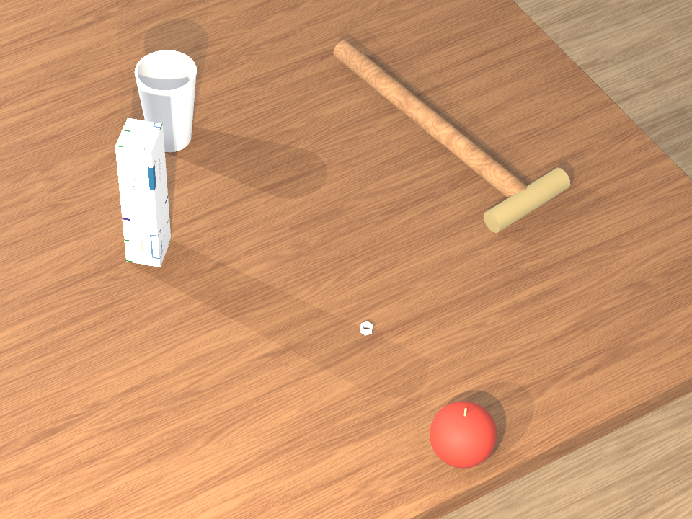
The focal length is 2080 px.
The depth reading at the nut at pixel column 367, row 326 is 2.25 m.
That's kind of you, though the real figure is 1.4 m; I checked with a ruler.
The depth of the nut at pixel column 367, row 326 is 1.4 m.
